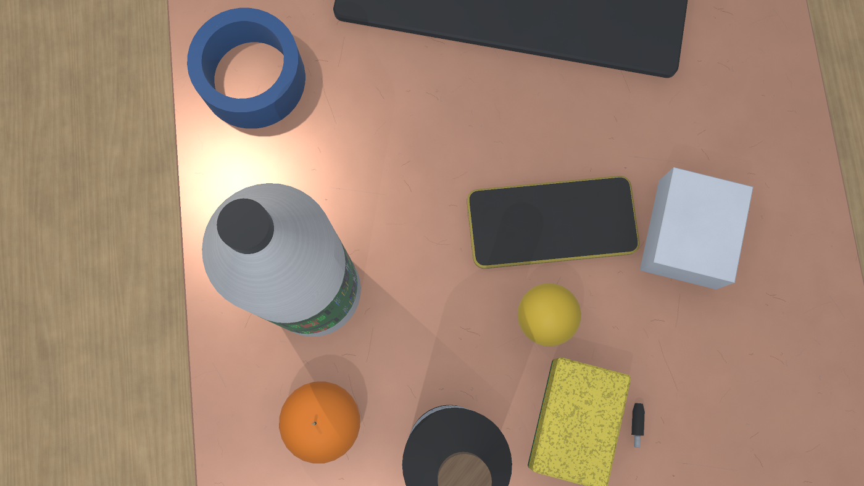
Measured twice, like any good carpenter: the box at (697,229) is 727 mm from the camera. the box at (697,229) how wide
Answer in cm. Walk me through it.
Depth ≈ 72.7 cm, as given
Edge pixels: (651, 218), (743, 238)
Size in pixels = √((743 - 651)² + (238 - 218)²) = 94 px
Focal length ≈ 840 px
Actual size = depth × size in pixels / focal length = 72.7 × 94 / 840 = 8.1 cm
